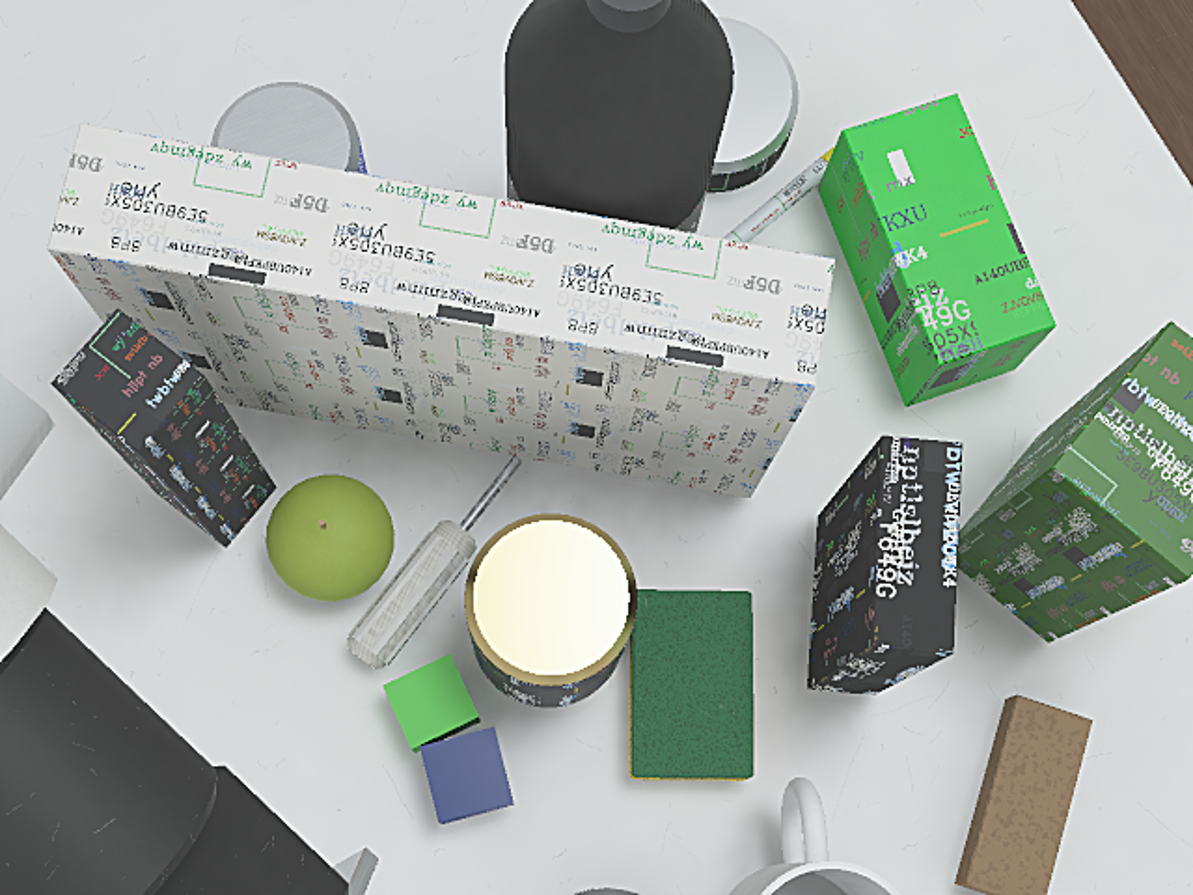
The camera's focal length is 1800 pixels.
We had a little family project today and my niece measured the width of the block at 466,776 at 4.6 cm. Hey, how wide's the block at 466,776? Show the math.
Physical size = 4.6 cm (from the question)
Answer: 4.6 cm
